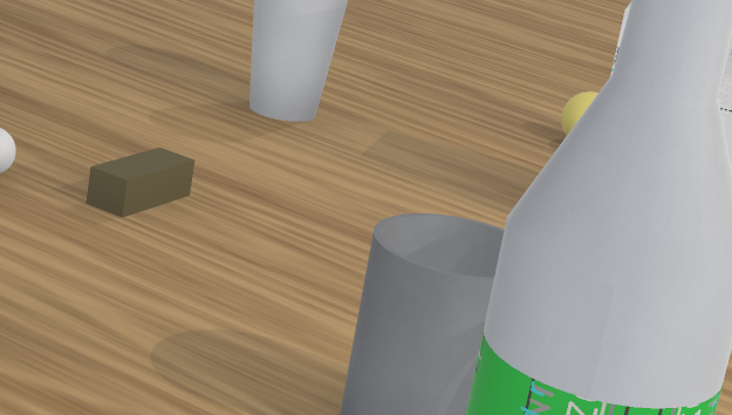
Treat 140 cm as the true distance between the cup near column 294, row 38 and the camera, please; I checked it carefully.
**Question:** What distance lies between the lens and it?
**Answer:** 140 cm.

